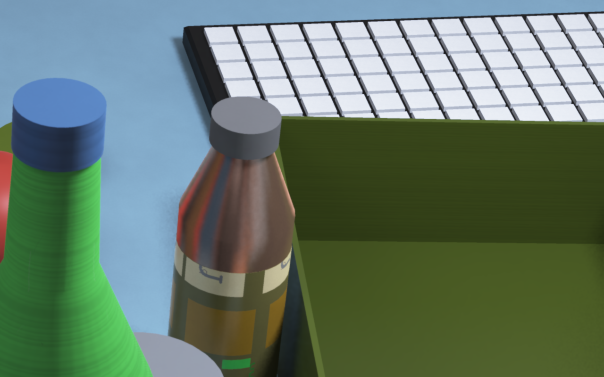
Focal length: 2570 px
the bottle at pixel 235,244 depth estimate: 1100mm
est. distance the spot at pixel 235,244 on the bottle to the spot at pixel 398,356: 155mm
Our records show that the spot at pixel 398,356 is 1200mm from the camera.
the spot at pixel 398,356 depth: 1200mm
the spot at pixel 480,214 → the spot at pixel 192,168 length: 154mm
